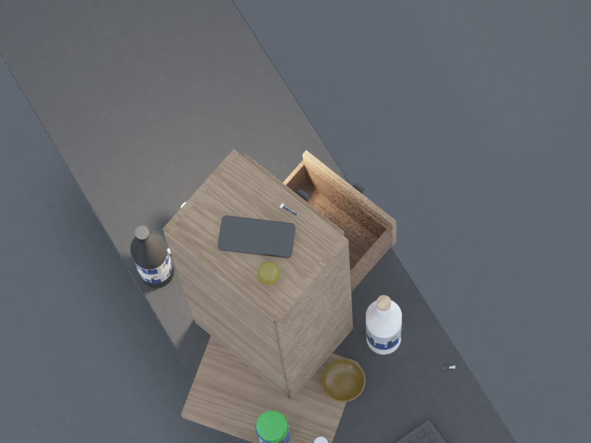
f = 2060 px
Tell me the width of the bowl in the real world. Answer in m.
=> 0.09 m
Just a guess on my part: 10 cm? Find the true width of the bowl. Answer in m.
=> 0.09 m
